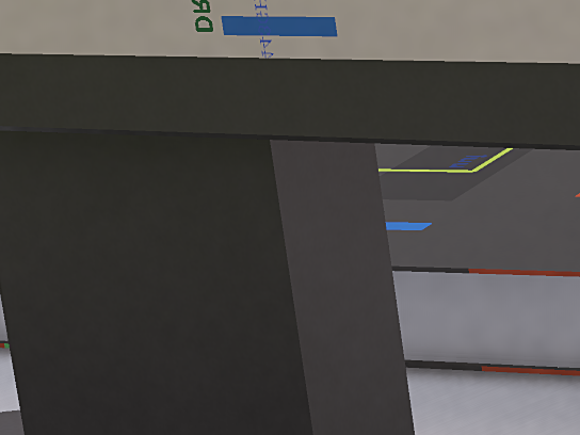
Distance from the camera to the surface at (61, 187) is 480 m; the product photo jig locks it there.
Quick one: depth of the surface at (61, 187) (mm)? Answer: That 480 m doesn't fit this picture. I'd estimate 479 mm.
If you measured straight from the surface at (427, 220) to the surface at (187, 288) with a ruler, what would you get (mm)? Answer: 183 mm.
